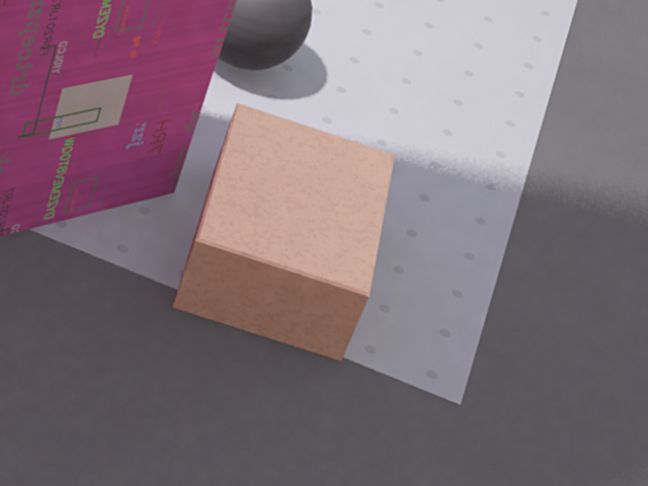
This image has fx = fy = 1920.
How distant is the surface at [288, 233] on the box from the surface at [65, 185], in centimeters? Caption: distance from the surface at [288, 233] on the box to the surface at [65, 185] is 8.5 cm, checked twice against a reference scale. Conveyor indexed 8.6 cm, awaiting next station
8.5
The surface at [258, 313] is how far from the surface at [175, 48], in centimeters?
10.1
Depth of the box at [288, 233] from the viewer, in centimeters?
70.4
